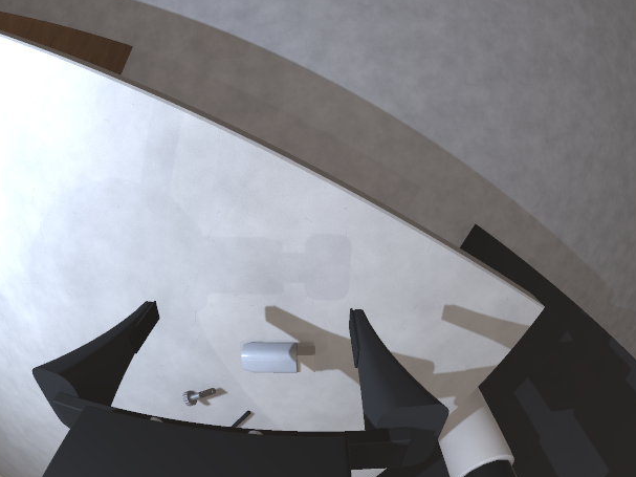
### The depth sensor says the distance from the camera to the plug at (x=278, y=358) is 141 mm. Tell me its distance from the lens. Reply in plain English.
In camera coordinates, the plug at (x=278, y=358) has a depth of 141 mm.

